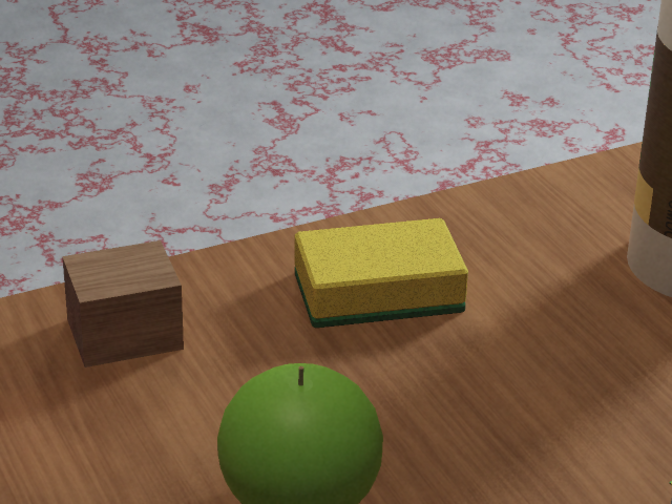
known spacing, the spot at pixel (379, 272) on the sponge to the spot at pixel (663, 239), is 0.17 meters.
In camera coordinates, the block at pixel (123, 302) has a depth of 0.962 meters.
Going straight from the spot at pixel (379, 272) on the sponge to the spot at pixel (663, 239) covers 0.17 meters.
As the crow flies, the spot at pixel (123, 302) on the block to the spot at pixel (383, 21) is 2.169 meters.
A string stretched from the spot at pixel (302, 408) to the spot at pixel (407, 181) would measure 1.809 meters.
